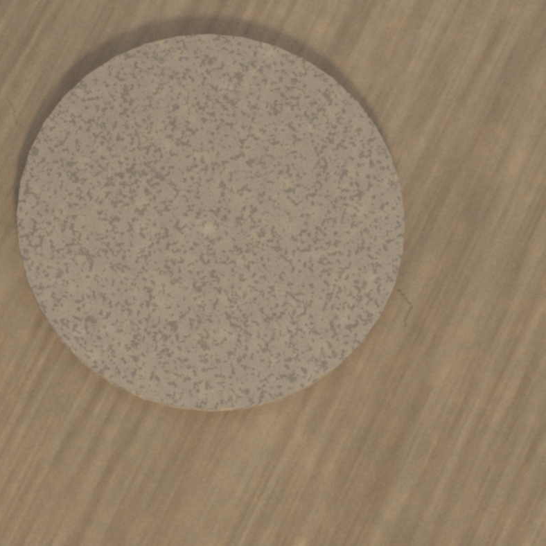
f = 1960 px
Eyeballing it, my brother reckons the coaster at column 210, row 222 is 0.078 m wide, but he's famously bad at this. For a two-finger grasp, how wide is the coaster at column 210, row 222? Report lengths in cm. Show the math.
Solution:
Distance ~ 51.9 cm
Edge pixels: (74, 86), (345, 357)
Size in pixels = sqrt((345 - 74)**2 + (357 - 86)**2) = 383 px
Physical size = distance * size in pixels / focal length = 51.9 * 383 / 1960 = 10.1 cm
